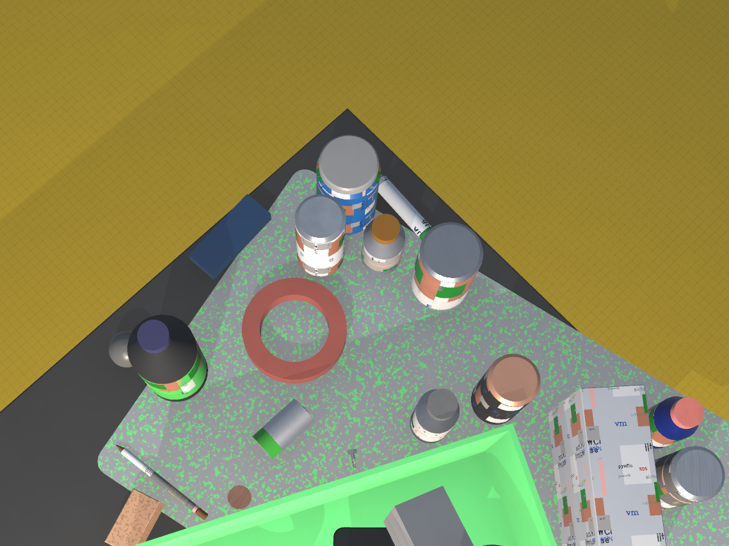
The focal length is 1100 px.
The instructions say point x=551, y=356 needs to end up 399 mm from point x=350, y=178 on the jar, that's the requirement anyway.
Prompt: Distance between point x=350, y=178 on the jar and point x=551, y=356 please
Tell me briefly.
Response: approx 312 mm

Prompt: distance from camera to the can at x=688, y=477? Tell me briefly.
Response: Depth: 1068 mm.

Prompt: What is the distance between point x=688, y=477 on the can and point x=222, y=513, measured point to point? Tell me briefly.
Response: approx 481 mm

